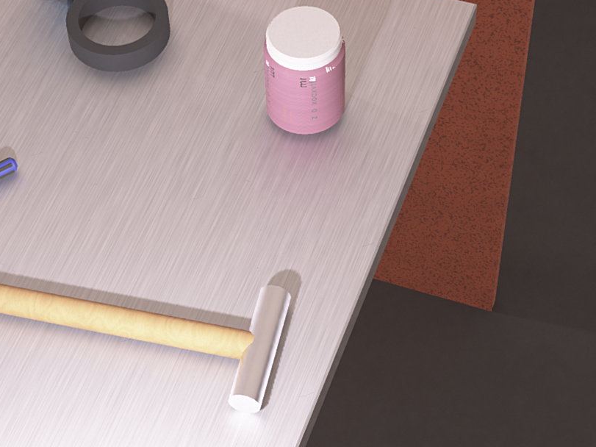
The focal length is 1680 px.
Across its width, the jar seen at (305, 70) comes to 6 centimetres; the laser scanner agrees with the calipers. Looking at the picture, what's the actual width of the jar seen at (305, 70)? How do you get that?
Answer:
Actual size ≈ 6.0 cm (as stated)
There's nothing to calculate: the width is 6.0 cm.
